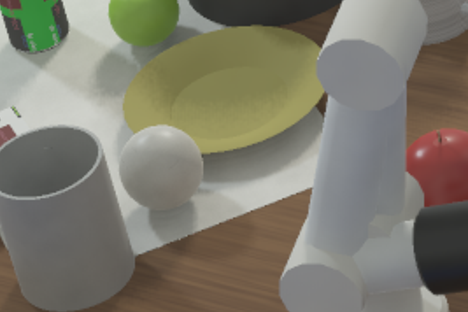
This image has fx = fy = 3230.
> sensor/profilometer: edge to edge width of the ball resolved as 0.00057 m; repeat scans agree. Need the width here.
It looks closer to 0.06 m, so I'd double-check that 0.00057 m.
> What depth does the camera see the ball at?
2.51 m.
